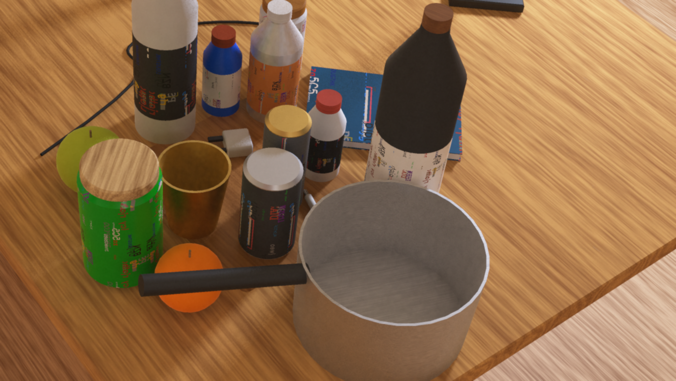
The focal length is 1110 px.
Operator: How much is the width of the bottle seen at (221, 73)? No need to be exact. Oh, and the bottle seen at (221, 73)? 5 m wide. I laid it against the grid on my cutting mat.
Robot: It looks closer to 5 centimetres, so I'd double-check that 5 m.
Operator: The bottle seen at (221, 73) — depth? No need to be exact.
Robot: 138 centimetres
